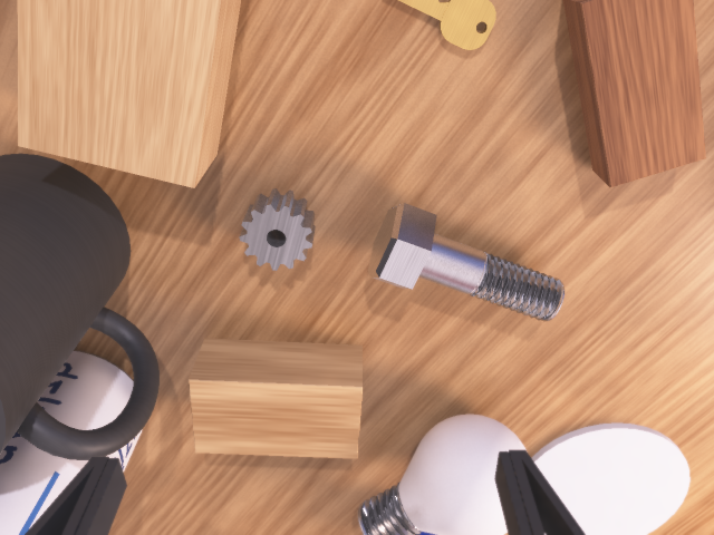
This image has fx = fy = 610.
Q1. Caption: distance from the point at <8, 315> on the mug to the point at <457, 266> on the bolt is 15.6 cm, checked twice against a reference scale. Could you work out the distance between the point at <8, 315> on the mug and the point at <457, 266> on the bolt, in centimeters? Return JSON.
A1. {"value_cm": 15.6}

